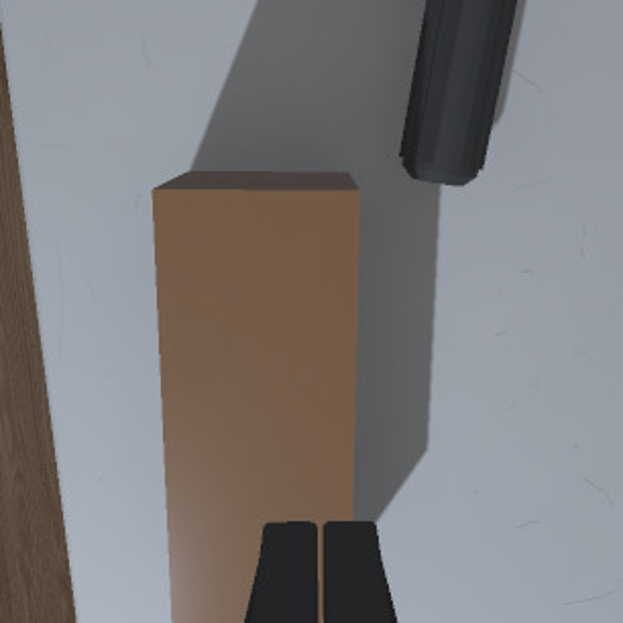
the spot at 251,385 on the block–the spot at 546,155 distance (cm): 10.5
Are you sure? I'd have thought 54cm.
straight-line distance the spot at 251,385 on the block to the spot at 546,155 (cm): 10.5
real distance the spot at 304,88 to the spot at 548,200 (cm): 7.6
